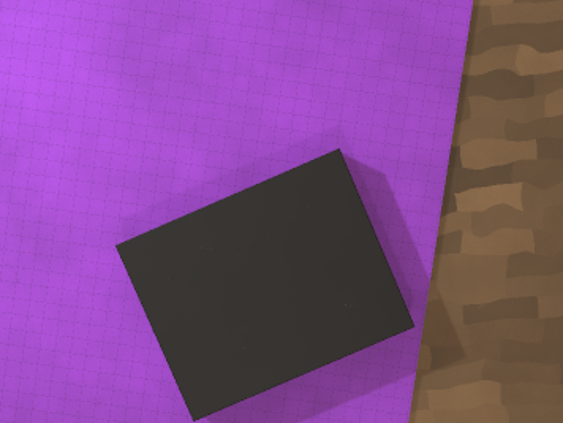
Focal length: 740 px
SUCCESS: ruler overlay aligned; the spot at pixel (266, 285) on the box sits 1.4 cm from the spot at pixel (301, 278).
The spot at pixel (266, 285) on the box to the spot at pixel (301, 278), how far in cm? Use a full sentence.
Going straight from the spot at pixel (266, 285) on the box to the spot at pixel (301, 278) covers 1.4 cm.

